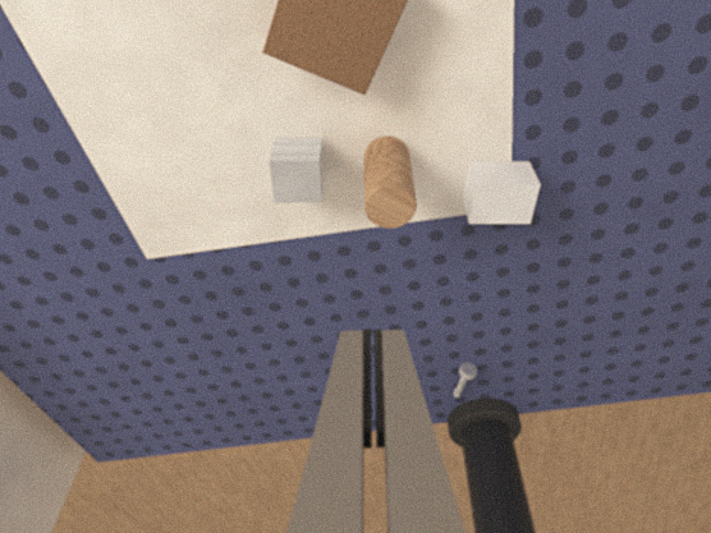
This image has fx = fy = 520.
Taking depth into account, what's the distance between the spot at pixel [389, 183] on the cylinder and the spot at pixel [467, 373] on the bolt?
300 millimeters
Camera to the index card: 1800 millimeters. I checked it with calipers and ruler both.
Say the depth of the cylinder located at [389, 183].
354 millimeters
